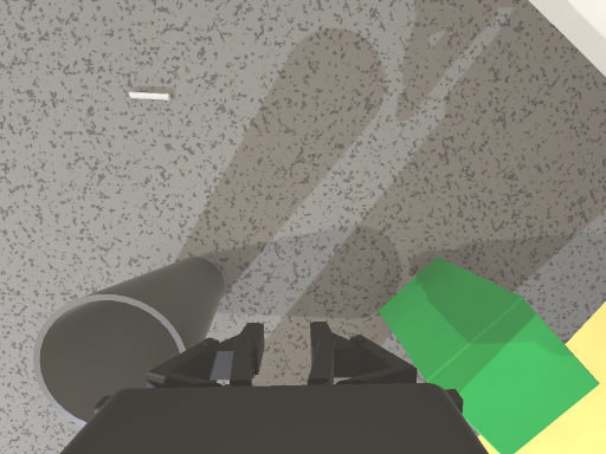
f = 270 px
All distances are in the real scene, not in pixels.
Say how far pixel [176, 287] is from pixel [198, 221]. 0.085 m
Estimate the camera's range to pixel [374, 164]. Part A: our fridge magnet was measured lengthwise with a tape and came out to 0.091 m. 0.228 m
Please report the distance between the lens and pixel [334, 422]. 0.076 m
